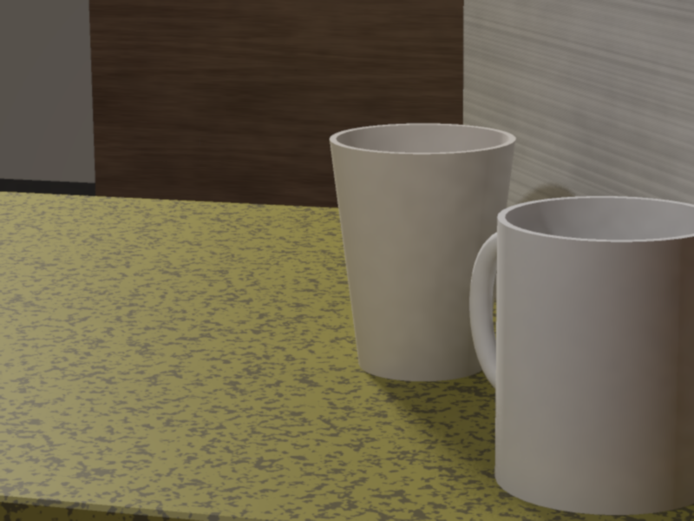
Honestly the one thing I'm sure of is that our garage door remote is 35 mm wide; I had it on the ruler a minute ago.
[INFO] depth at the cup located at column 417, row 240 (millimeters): 955
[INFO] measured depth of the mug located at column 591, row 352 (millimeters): 782
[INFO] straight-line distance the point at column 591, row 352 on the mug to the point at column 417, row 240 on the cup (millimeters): 189
